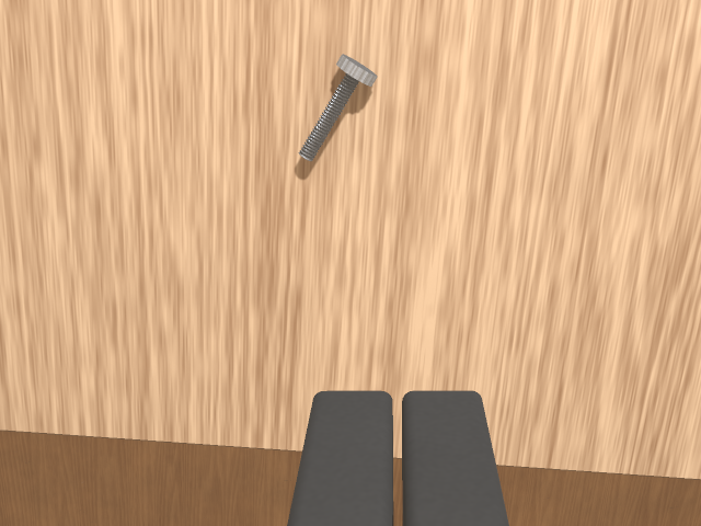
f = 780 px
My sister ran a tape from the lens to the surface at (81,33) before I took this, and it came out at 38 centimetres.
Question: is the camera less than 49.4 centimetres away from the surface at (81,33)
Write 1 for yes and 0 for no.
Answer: 1

